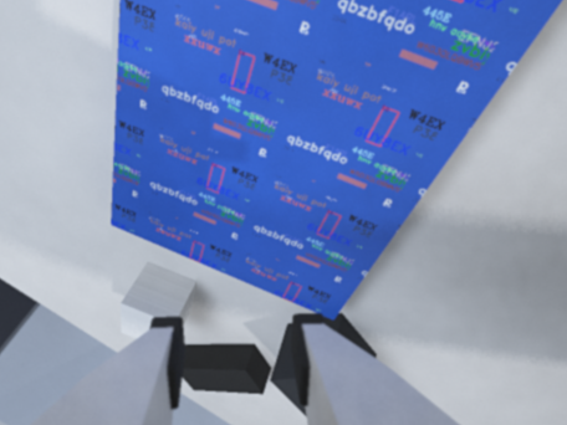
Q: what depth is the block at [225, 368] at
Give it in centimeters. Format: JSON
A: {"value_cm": 31.4}
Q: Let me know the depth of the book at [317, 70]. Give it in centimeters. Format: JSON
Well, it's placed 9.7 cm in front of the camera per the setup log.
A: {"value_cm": 9.7}
